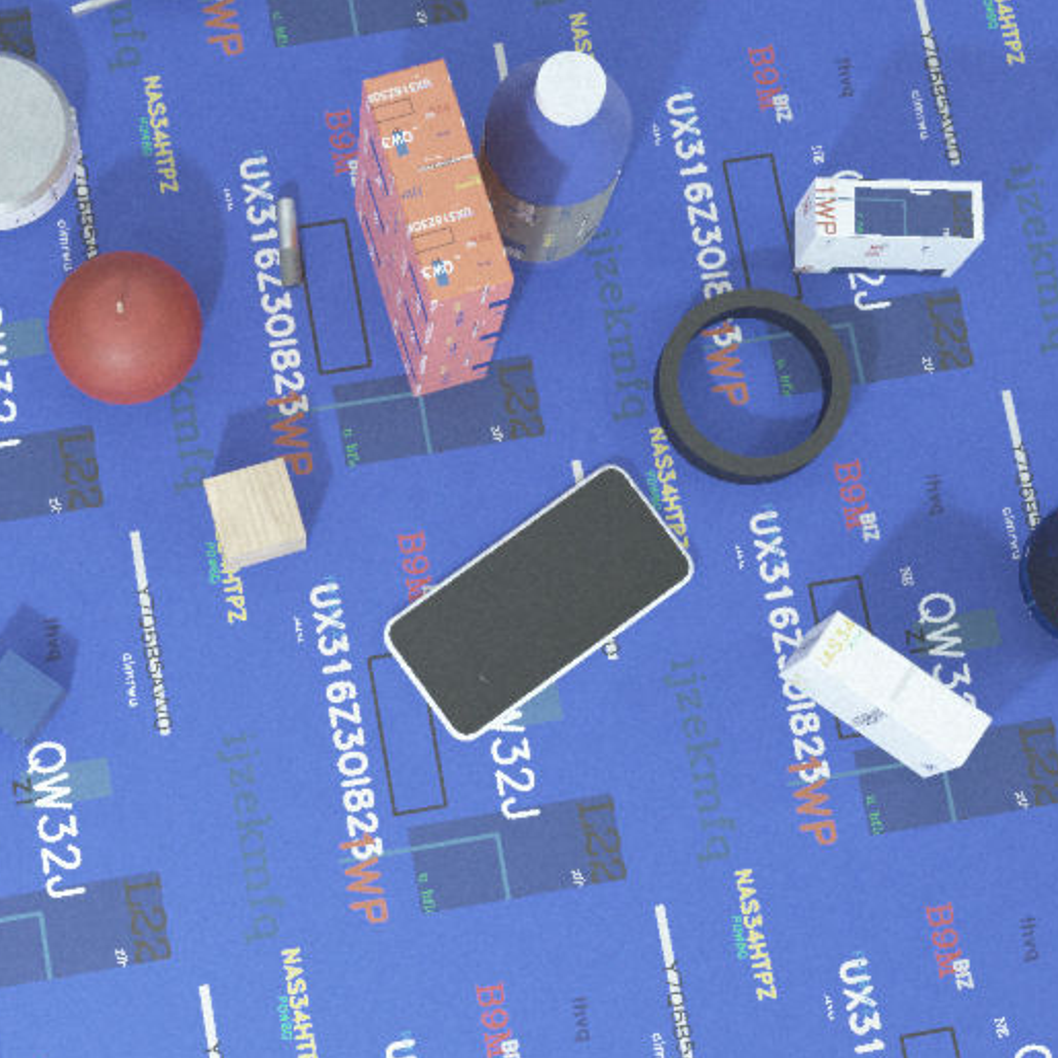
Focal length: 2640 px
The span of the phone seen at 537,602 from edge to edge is 0.07 m.
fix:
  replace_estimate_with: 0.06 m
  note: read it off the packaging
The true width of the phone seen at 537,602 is 0.06 m.
